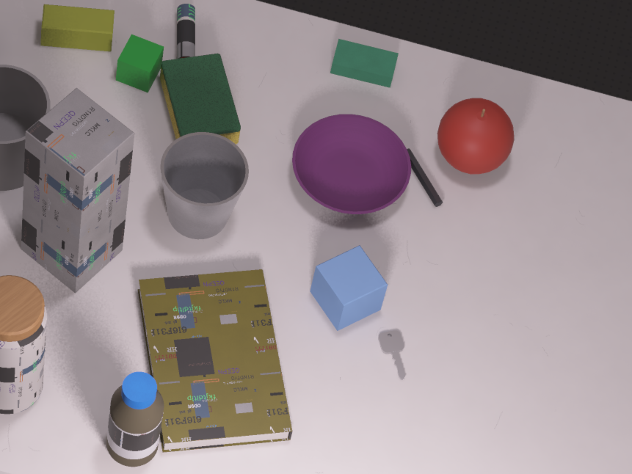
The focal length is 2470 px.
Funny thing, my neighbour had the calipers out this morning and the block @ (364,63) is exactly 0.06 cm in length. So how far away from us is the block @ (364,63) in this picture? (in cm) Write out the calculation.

0.06 cm can't be right, so I'll go by the picture.
True size ≈ 6.1 cm
Opposite edges: (334, 55), (394, 70)
Size in the image = sqrt((394 - 334)^2 + (70 - 55)^2) = 62 px
Depth = focal length * true size / size in the image = 2470 * 6.1 / 62 = 243.0 cm
